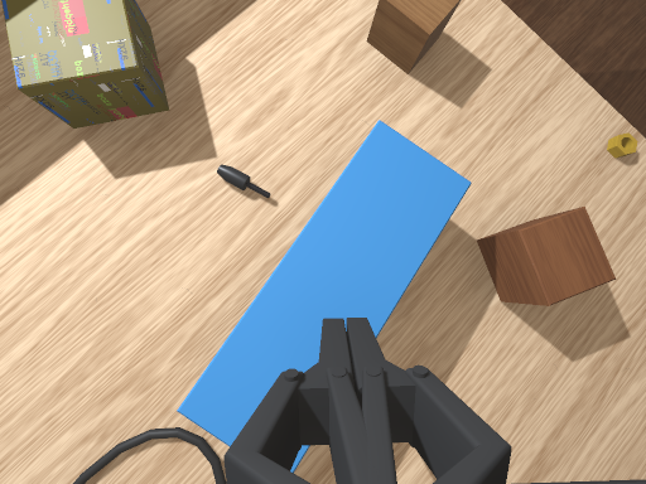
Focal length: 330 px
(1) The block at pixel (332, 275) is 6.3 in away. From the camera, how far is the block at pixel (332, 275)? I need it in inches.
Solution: 6.3 in.
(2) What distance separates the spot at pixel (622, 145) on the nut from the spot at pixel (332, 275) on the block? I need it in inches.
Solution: Around 9.7 in.
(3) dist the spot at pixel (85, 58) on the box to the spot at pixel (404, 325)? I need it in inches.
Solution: Around 9.2 in.
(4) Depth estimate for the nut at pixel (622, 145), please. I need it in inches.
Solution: Around 9.5 in.
